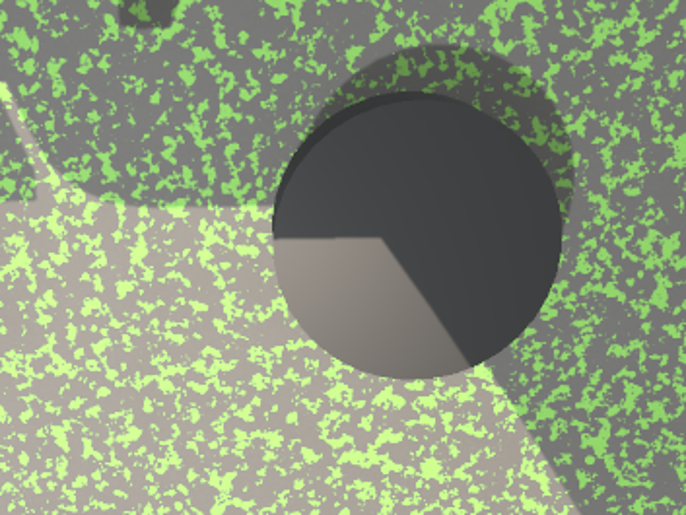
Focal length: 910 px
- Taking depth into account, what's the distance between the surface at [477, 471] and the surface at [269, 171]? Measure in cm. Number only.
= 6.9
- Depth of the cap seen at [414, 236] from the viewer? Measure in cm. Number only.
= 14.7
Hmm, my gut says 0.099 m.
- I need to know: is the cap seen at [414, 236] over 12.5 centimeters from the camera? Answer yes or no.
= yes
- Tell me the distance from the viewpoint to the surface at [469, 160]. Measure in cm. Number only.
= 14.4
